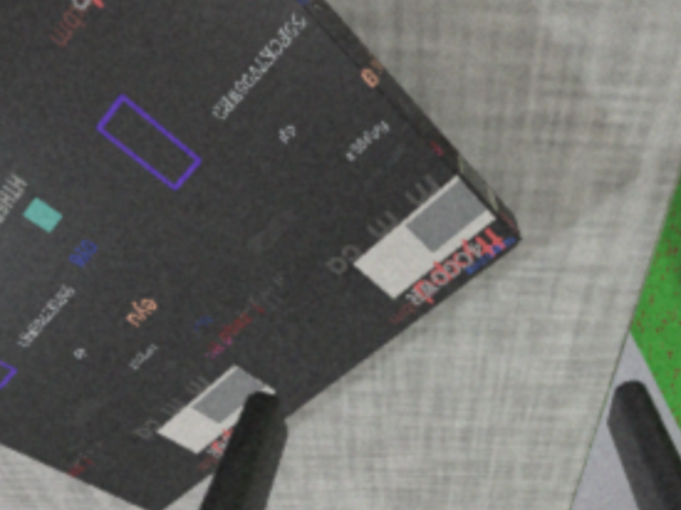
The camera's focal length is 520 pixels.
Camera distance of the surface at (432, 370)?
Maybe 13.7 centimeters.
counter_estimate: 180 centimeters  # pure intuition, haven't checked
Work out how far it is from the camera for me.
The depth is 13.7 centimeters.
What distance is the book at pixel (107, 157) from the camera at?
The book at pixel (107, 157) sits about 10.7 centimeters away.
